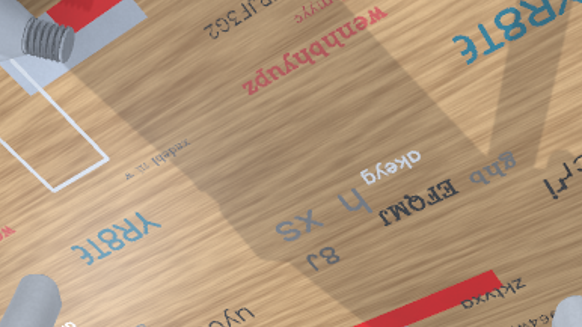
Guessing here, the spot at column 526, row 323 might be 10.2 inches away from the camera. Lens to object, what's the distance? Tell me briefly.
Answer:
I'd estimate 11.5 inches.
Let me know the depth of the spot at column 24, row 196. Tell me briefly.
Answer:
It's about 11.1 inches away.
